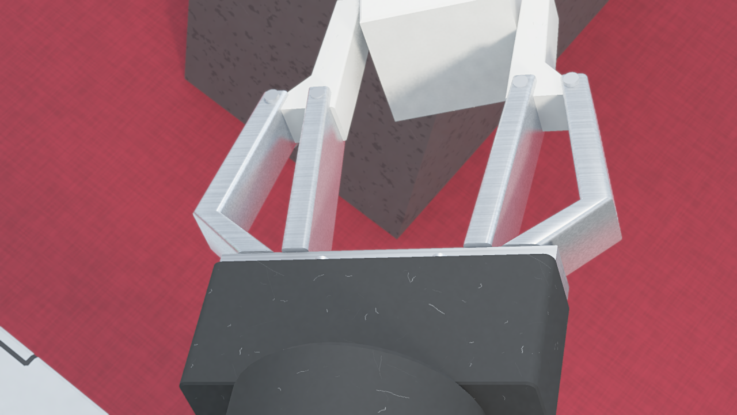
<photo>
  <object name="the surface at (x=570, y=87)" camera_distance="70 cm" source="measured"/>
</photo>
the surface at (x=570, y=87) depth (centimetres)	70
